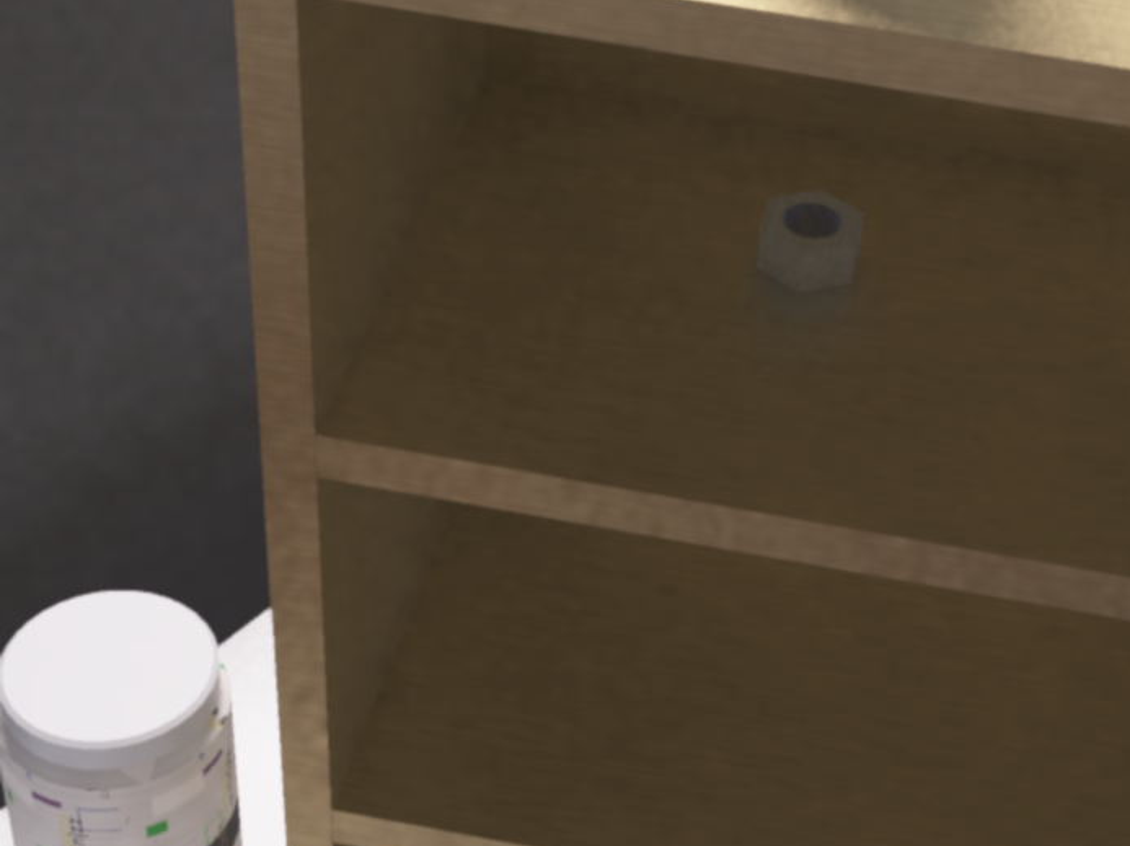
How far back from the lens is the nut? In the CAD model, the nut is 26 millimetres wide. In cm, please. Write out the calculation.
Physical size = 2.6 cm (your figure)
Opposite edges: (761, 234), (858, 246)
Apparent size = sqrt((858 - 761)**2 + (246 - 234)**2) = 98 px
Focal length ~ 2490 px
Distance from the camera = focal length * physical size / apparent size = 2490 * 2.6 / 98 = 66.1 cm
